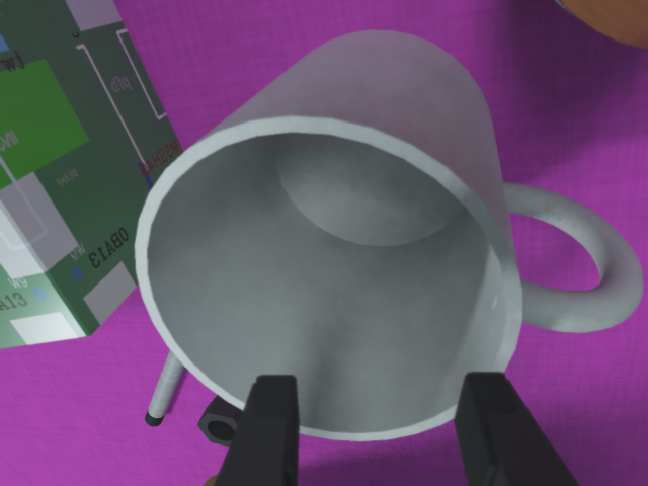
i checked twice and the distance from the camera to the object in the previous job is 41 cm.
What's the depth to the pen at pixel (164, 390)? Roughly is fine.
29 cm

